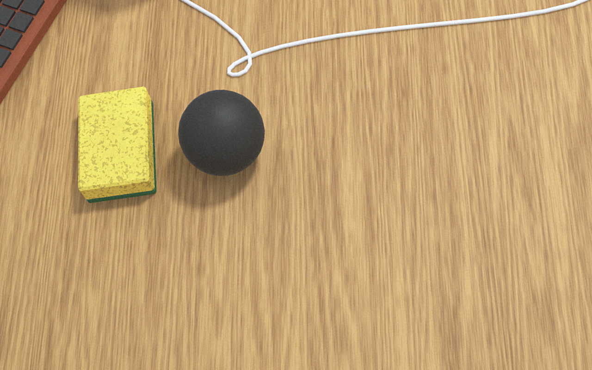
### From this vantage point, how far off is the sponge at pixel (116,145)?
0.73 m

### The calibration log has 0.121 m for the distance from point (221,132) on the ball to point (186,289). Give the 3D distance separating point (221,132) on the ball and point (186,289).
0.121 m

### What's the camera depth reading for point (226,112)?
0.684 m

